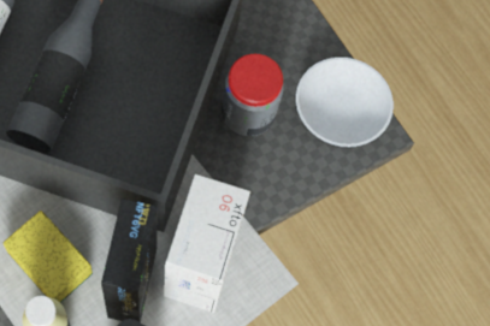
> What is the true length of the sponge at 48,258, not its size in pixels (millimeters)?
Around 98 millimeters
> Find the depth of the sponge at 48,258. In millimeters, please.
Around 1191 millimeters
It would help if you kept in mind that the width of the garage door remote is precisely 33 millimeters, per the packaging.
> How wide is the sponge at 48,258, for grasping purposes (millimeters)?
Around 62 millimeters
